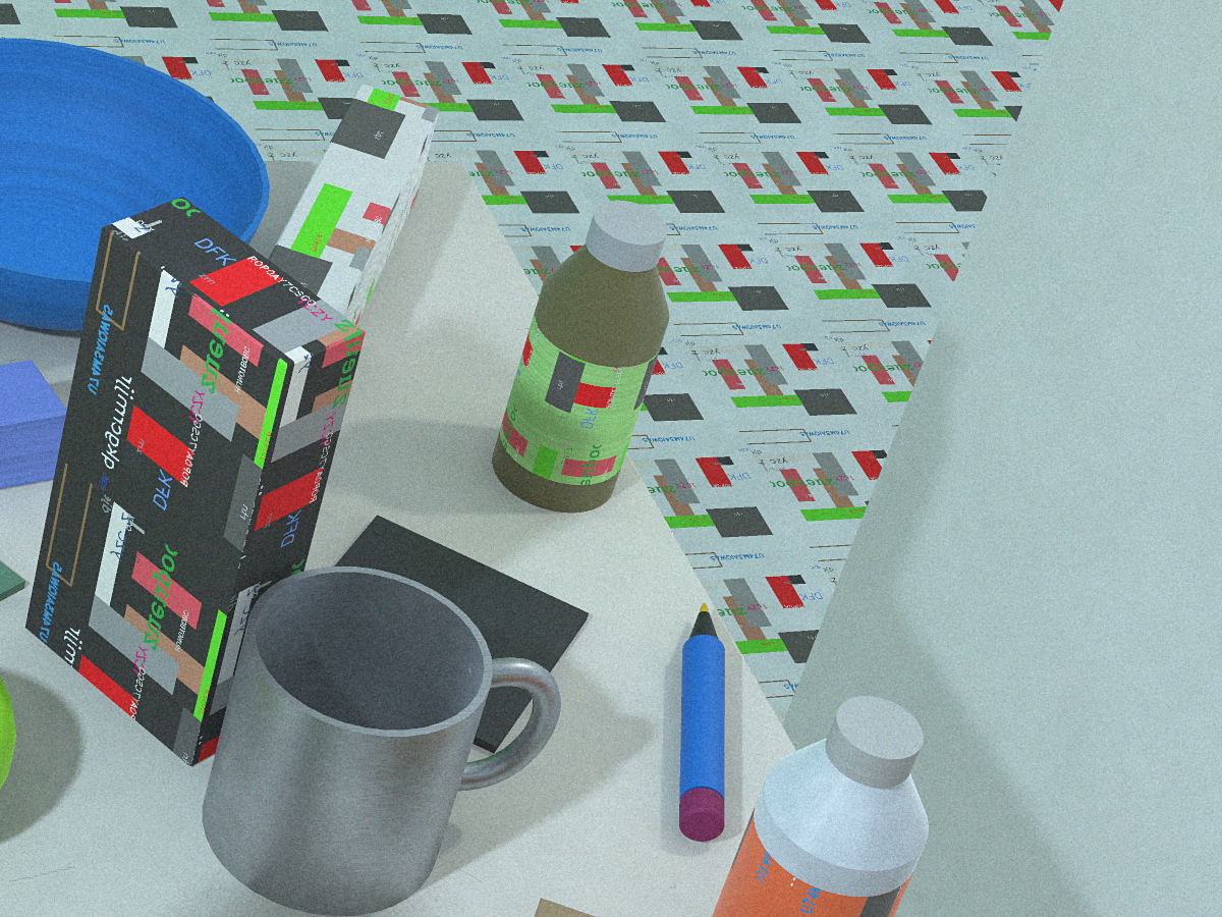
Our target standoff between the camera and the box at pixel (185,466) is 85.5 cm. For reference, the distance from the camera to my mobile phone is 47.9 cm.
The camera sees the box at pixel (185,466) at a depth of 107.9 cm.
